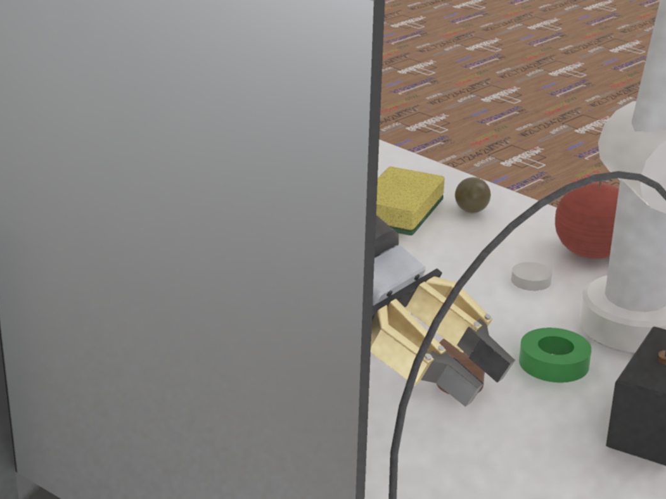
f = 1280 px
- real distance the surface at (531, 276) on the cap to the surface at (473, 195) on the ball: 15.9 centimetres
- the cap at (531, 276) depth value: 127 centimetres
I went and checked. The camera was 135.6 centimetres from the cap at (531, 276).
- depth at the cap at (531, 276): 135.6 centimetres
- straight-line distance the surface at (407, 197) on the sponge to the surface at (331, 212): 88 centimetres
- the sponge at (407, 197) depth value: 148 centimetres
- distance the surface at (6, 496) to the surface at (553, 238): 78 centimetres
